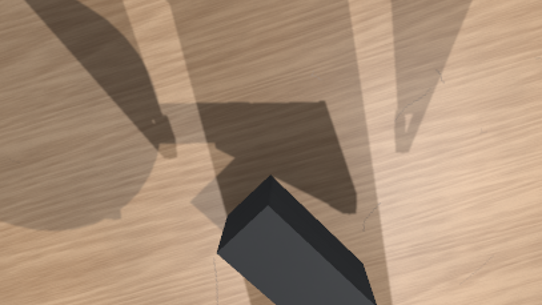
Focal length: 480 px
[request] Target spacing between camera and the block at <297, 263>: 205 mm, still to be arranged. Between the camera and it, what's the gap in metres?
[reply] 0.183m
